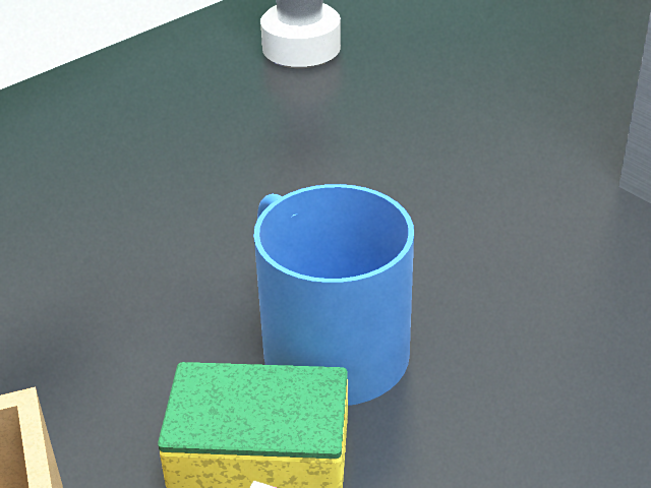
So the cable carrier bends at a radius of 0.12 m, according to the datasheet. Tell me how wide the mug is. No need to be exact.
~0.08 m.
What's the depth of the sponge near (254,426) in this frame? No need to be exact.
~0.55 m.
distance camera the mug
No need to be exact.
~0.56 m.
